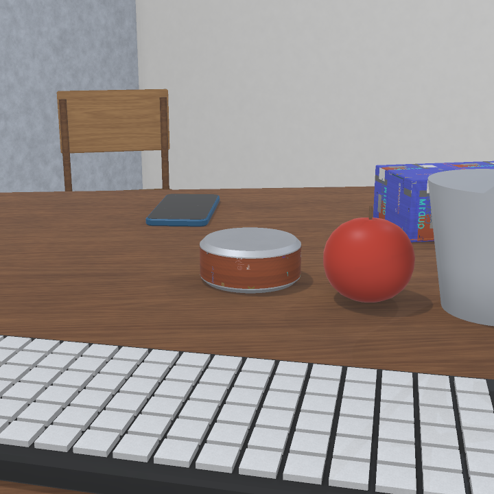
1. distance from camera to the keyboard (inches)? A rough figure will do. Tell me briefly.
Maybe 14 inches.
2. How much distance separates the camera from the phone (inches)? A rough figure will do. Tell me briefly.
Around 33 inches.
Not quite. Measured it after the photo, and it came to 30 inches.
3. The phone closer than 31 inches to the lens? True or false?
True.
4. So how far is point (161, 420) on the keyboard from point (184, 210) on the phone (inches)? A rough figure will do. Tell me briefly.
It comes to 18 inches.
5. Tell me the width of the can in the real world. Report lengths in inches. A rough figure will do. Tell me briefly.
3 inches wide.
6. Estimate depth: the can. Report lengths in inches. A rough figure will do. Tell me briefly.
The depth is 20 inches.
